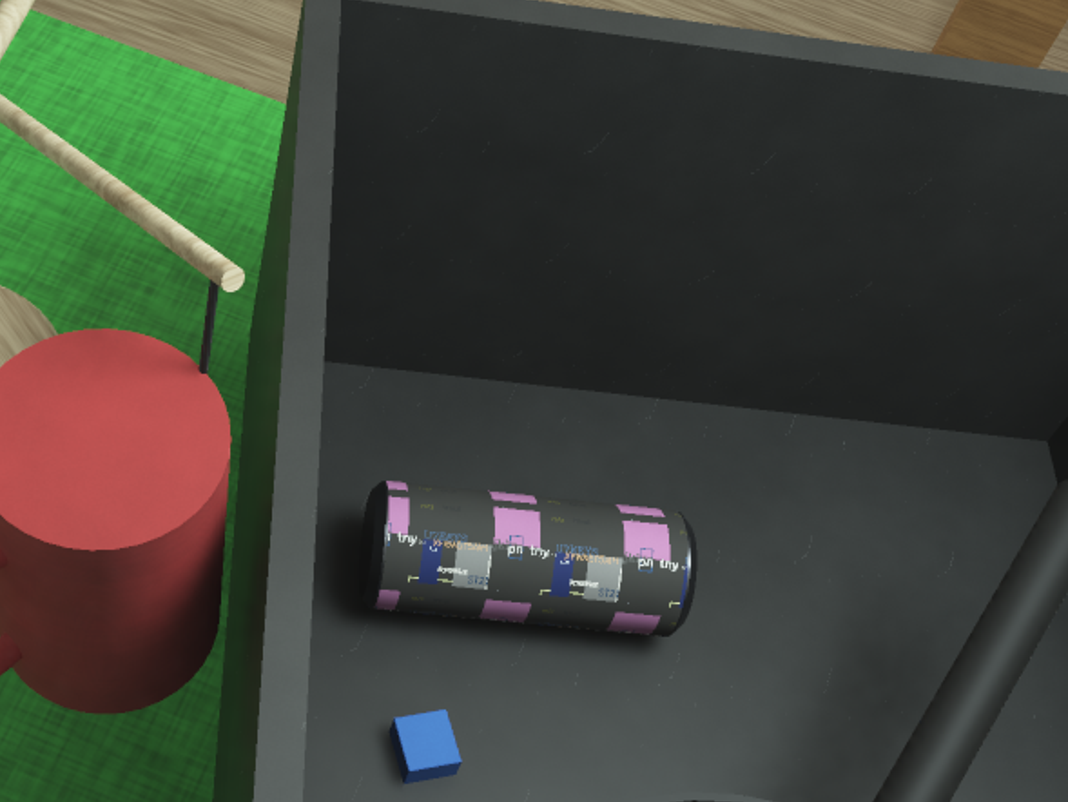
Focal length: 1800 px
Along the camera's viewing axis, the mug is 20.1 inches out.
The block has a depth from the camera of 28 inches.
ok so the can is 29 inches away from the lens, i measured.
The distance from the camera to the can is 29 inches.
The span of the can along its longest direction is 5.5 inches.
